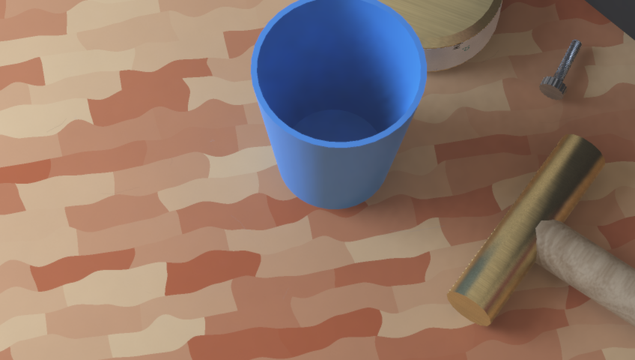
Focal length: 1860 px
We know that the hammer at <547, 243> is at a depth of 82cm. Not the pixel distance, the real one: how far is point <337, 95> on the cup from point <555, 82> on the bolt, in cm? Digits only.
10.2
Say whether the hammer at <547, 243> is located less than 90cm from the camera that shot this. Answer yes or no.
yes
